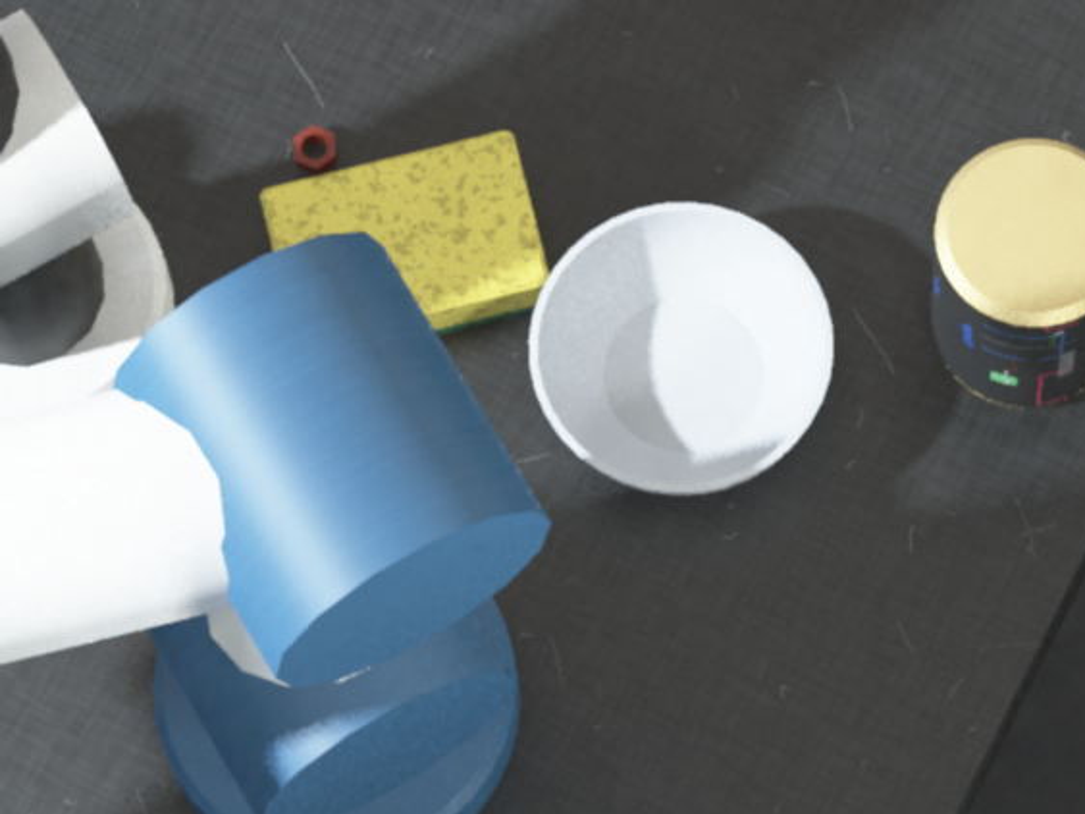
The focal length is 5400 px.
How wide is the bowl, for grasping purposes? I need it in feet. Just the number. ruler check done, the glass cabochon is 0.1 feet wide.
0.4
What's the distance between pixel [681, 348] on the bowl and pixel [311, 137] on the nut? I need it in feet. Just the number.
0.6
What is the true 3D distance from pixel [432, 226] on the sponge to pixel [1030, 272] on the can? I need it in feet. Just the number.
0.8
